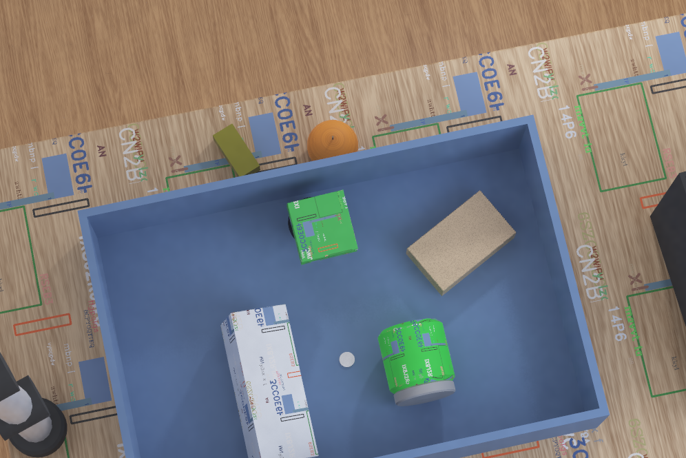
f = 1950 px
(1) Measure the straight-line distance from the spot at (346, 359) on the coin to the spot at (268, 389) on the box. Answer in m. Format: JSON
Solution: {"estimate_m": 0.13}
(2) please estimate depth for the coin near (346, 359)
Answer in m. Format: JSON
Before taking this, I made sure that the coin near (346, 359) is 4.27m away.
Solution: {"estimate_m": 4.27}
